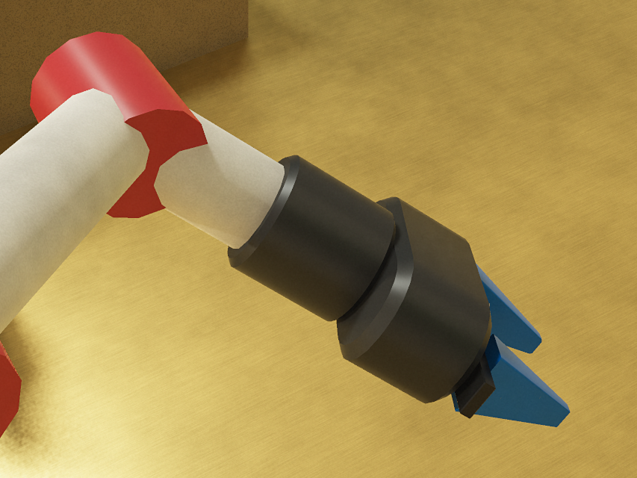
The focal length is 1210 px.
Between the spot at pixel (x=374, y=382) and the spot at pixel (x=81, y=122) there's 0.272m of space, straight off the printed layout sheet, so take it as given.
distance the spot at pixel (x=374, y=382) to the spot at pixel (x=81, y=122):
0.272m
